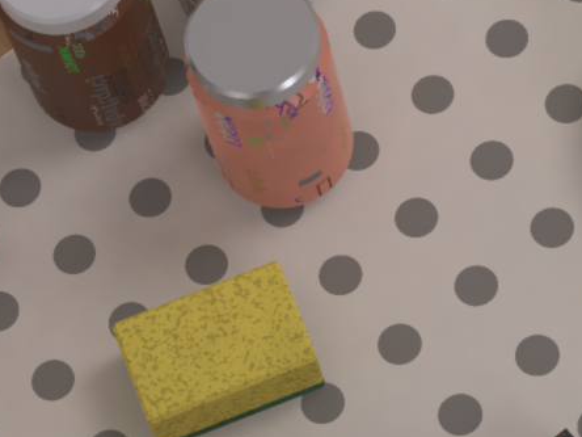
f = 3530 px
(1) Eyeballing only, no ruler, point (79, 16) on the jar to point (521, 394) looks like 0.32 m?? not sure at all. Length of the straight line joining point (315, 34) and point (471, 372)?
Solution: ~0.19 m
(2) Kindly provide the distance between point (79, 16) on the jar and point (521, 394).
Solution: ~0.28 m
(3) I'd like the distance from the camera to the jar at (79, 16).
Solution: ~1.66 m
